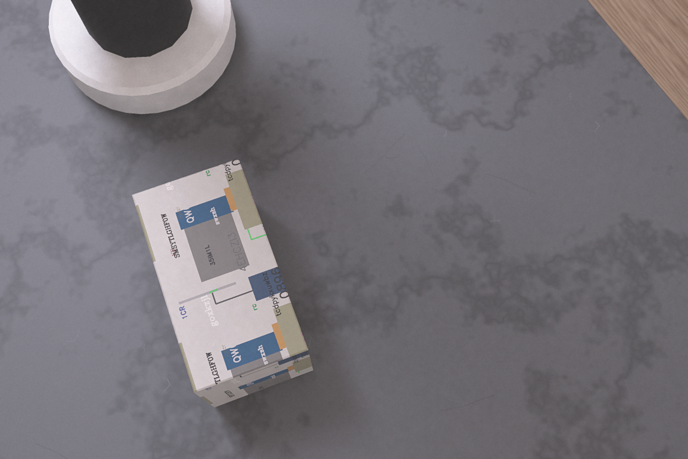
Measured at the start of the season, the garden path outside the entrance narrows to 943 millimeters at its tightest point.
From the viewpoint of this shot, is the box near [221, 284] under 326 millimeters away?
No.
